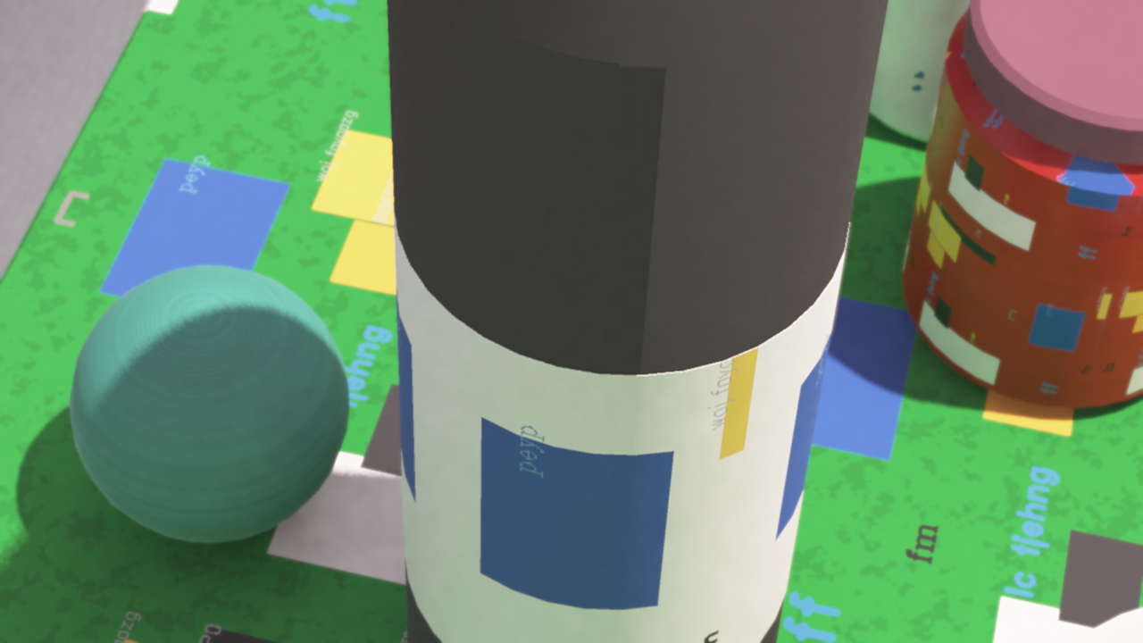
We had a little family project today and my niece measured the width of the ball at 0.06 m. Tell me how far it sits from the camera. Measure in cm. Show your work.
Physical size = 6.0 cm (your figure)
Edges: (73, 378), (346, 429)
Size in pixels = √((346 − 73)² + (429 − 378)²) = 278 px
Focal length ≈ 2470 px
Depth = focal length × physical size / size in pixels = 2470 × 6.0 / 278 = 53.3 cm
